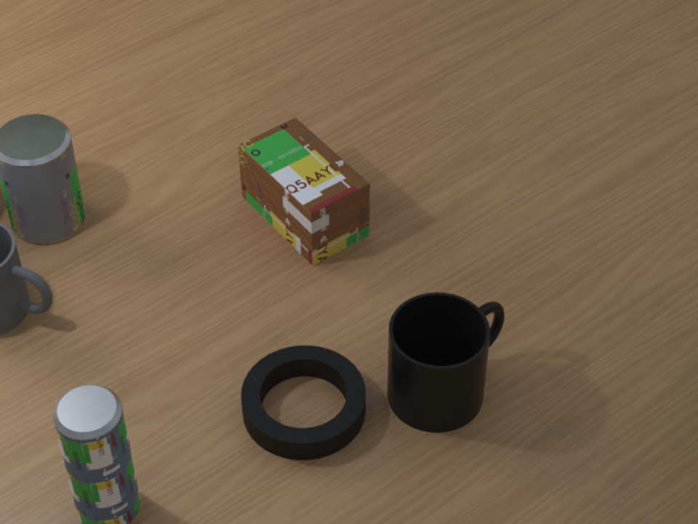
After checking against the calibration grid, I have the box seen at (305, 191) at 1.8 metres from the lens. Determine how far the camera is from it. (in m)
1.8 metres
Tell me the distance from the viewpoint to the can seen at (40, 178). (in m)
~1.782 metres
